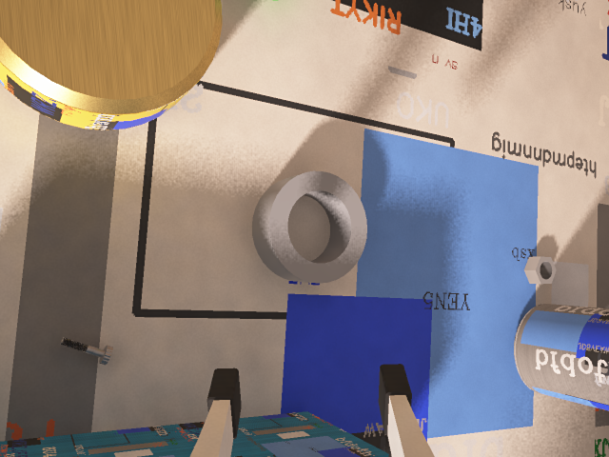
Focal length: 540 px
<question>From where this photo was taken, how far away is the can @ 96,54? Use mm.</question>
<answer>184 millimetres</answer>
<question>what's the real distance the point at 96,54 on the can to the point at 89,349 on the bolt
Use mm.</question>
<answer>107 millimetres</answer>
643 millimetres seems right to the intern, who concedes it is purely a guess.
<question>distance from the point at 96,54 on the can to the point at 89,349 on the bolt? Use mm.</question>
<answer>107 millimetres</answer>
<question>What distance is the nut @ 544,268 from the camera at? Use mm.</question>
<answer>327 millimetres</answer>
